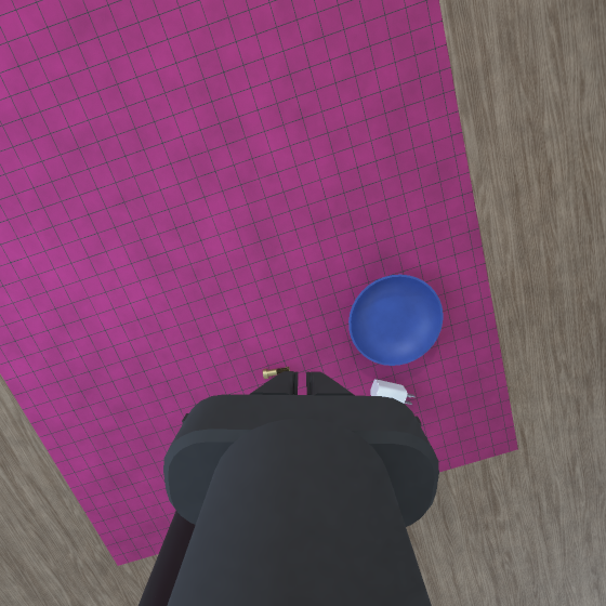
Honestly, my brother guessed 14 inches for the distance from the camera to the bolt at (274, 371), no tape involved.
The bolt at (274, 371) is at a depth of 19 inches.
